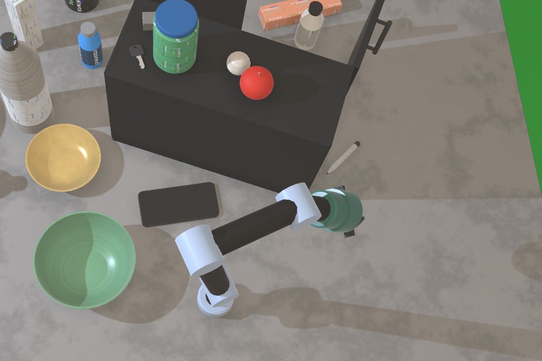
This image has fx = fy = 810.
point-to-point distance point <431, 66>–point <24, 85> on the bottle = 3 ft.
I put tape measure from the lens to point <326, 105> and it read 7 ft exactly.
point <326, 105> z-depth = 7 ft.
